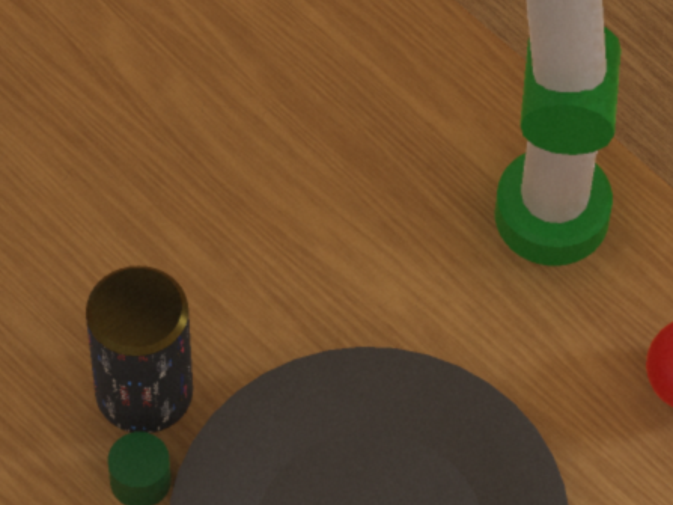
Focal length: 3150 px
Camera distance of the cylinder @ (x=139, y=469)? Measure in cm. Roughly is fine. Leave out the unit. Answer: 209
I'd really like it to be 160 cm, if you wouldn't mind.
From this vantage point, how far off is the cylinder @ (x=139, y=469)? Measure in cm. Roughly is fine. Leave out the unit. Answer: 209
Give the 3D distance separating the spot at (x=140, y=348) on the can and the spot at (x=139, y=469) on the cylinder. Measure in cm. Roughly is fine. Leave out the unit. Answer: 10
